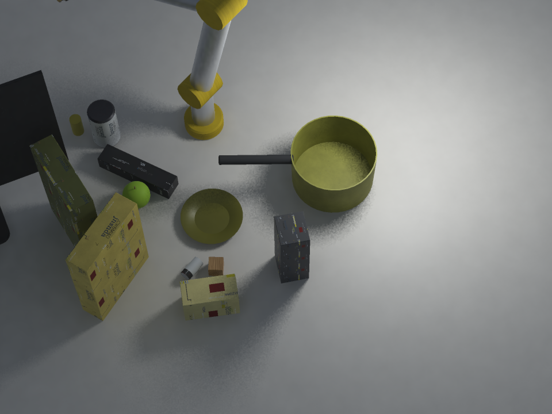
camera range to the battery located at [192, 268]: 2.95 m
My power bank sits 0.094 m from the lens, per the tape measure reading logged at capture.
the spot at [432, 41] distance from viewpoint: 3.27 m
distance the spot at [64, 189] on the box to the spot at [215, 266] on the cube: 0.41 m
